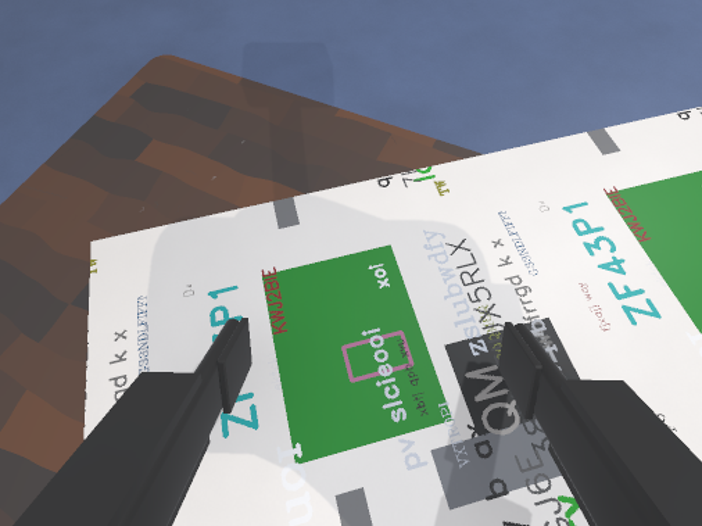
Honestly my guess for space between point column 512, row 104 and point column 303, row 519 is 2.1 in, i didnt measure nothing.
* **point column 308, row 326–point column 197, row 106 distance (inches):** 5.3
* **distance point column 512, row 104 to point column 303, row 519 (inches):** 8
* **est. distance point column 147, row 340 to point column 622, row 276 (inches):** 7.3
